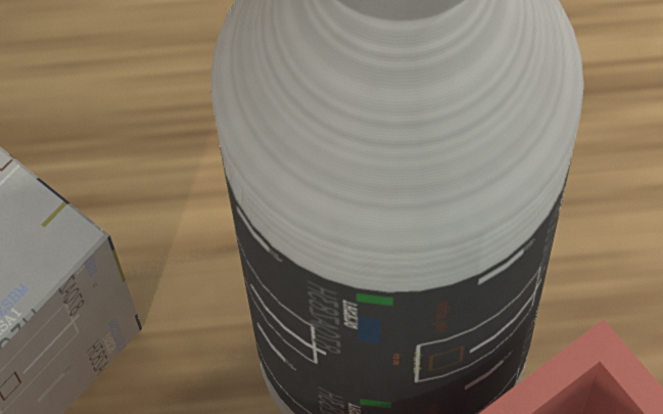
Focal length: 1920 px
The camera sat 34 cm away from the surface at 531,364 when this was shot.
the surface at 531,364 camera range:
34 cm
